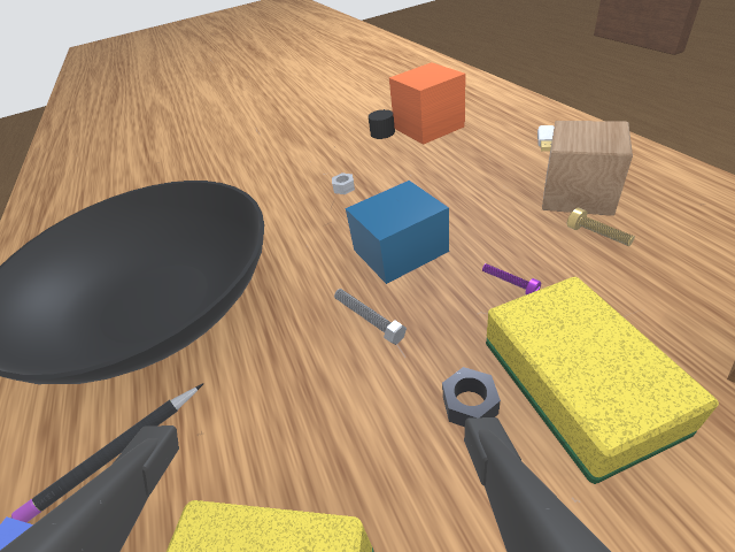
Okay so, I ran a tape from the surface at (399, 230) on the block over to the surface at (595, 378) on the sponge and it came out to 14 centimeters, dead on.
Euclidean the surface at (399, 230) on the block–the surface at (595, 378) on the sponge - 14 centimeters.
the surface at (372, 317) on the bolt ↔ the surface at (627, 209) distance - 21.3 centimeters.
